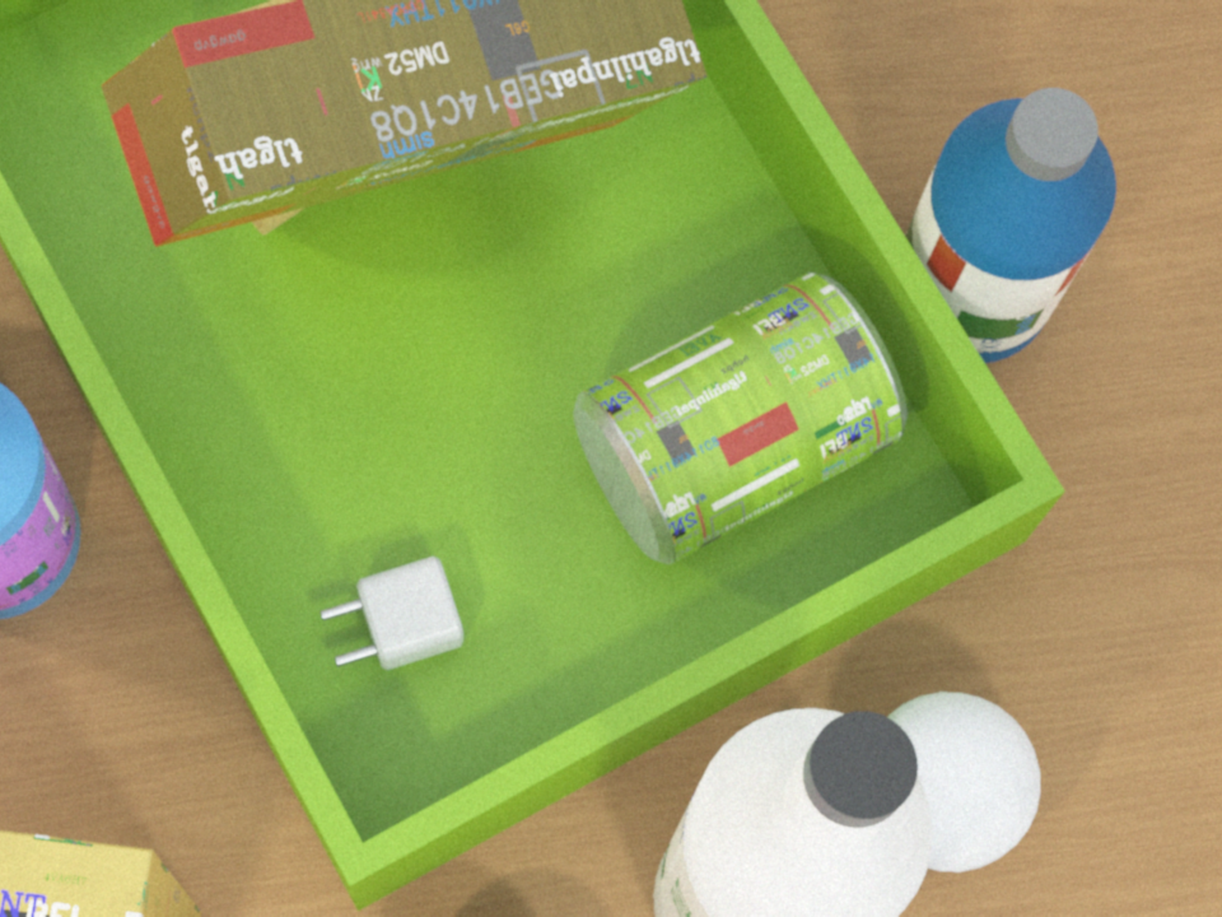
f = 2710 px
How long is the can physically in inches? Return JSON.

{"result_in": 4.8}

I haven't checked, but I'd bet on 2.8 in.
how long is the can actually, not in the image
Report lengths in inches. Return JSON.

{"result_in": 4.8}

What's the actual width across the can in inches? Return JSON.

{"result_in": 2.9}

